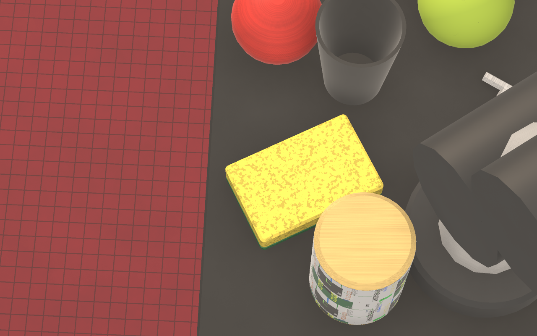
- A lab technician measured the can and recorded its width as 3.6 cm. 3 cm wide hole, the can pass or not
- No
